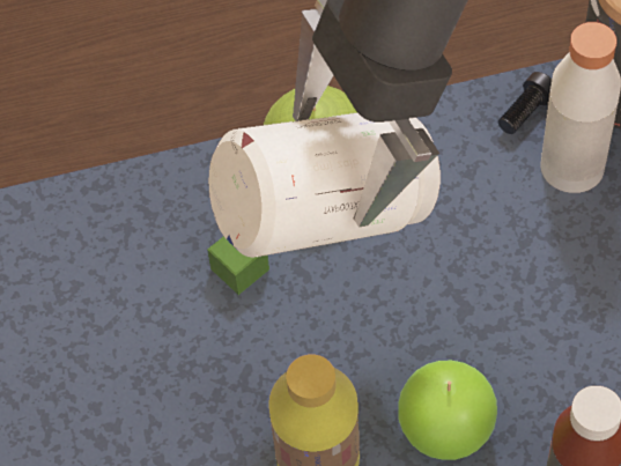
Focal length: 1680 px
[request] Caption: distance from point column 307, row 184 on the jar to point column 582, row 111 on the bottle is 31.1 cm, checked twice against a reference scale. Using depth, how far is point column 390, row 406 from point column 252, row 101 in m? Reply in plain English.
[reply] 1.399 meters
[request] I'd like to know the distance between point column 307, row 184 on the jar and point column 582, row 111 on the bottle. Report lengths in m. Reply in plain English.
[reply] Straight line: 0.311 meters.
